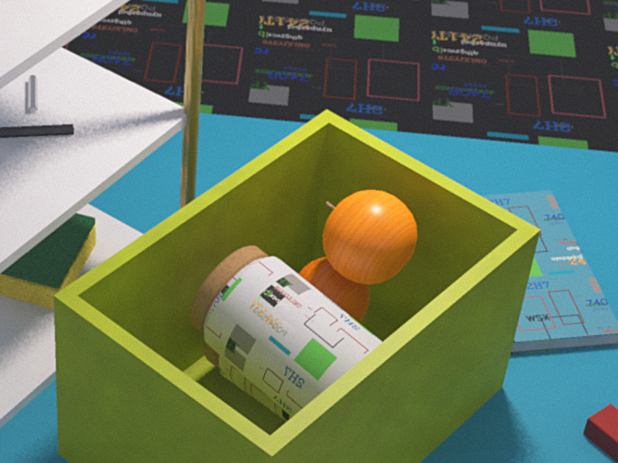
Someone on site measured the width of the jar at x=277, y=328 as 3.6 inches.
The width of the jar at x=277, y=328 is 3.6 inches.
